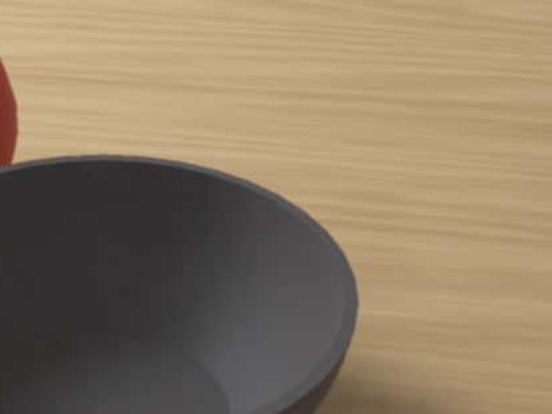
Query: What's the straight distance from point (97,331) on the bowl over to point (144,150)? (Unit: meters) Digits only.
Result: 0.104
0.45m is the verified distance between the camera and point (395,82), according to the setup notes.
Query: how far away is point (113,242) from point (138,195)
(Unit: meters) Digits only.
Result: 0.014
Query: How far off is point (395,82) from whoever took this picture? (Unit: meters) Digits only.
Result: 0.45
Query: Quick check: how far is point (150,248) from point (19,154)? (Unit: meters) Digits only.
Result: 0.098
